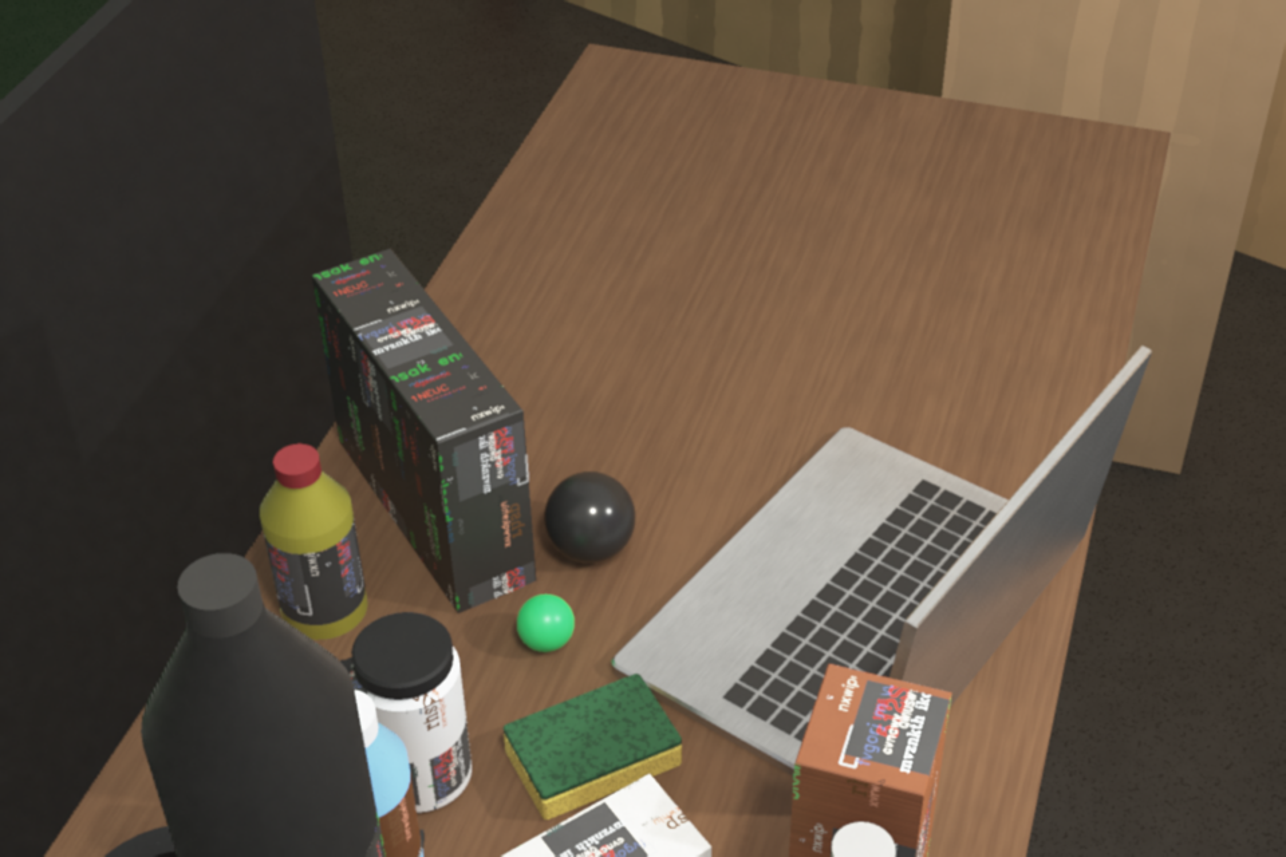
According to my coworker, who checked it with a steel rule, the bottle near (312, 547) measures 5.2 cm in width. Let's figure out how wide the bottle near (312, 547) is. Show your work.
Real size = 5.2 cm (given)
There's nothing to calculate: the width is 5.2 cm.
